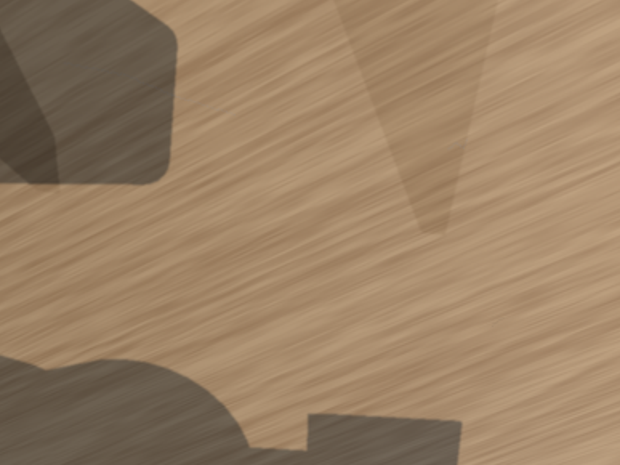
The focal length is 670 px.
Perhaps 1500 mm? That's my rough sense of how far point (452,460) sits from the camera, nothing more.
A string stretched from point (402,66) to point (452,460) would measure 94 mm.
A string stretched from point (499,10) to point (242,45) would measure 52 mm.
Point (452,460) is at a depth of 160 mm.
